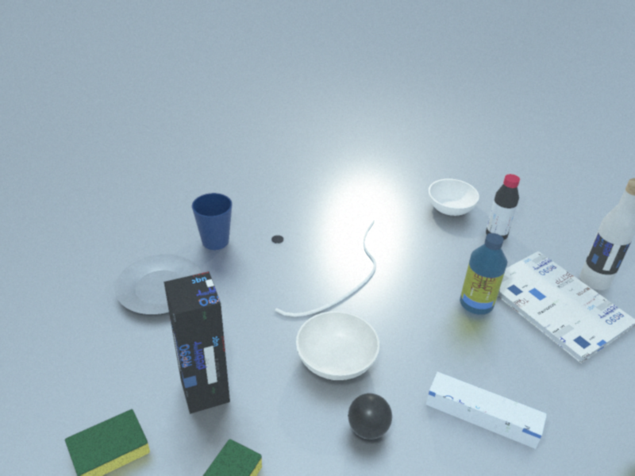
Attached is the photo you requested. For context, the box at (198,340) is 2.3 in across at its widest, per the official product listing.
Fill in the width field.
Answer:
No need to estimate: it's 2.3 in.
